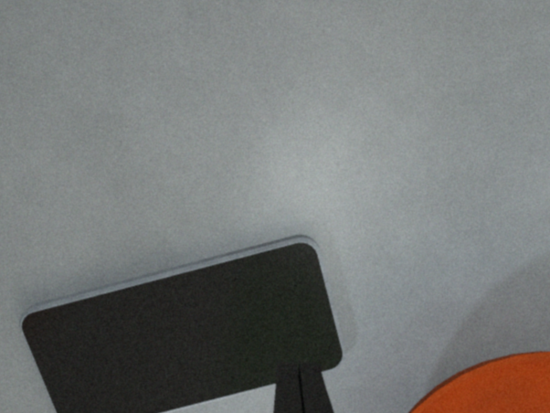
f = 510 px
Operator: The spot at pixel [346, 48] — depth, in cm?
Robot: 22.9 centimetres
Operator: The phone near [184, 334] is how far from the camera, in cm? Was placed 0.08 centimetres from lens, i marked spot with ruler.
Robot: Roughly 24.9 centimetres. The 0.08 centimetres figure must have the wrong number or unit.
